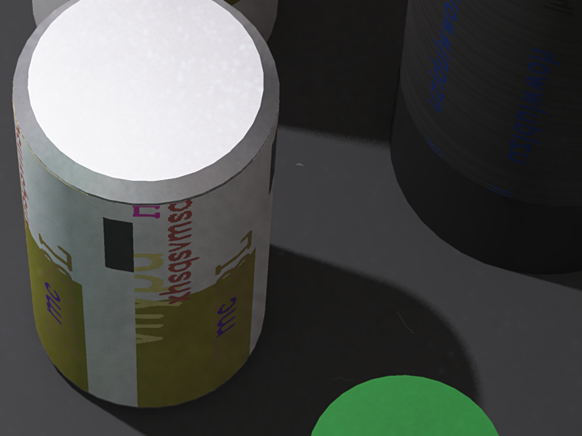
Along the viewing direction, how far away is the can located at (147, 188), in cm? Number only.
61.1

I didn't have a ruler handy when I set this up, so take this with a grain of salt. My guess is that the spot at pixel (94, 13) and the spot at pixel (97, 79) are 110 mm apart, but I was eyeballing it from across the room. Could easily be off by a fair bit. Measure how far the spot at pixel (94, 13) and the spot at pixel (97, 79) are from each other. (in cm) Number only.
2

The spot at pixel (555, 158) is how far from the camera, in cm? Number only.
68.6

